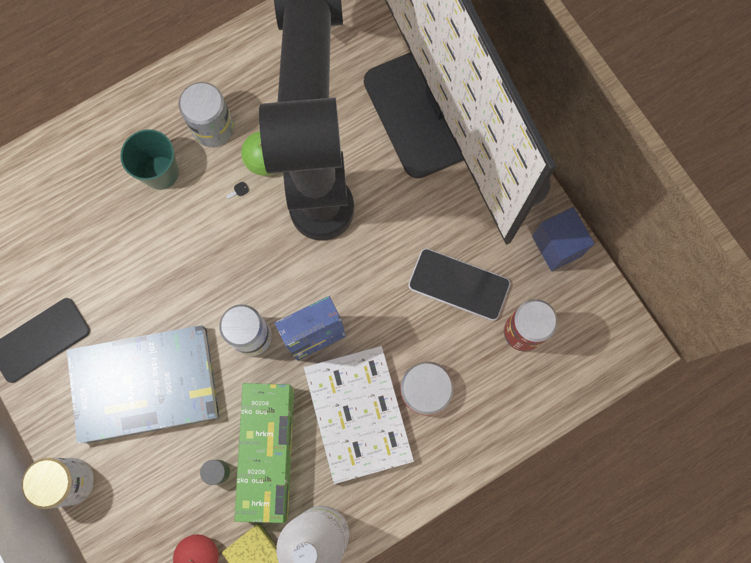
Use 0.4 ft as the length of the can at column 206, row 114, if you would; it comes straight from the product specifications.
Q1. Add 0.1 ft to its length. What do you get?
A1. It works out to 0.5 ft.

